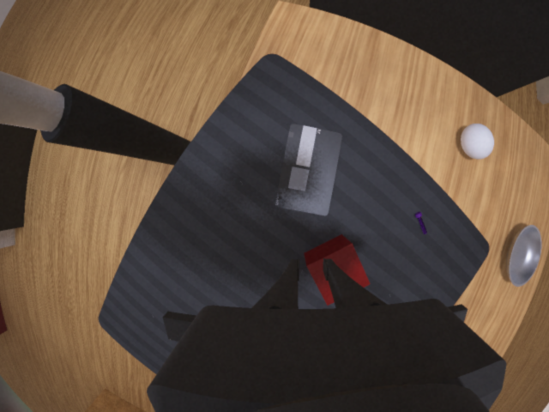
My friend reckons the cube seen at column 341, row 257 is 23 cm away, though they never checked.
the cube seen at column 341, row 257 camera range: 19.8 cm.
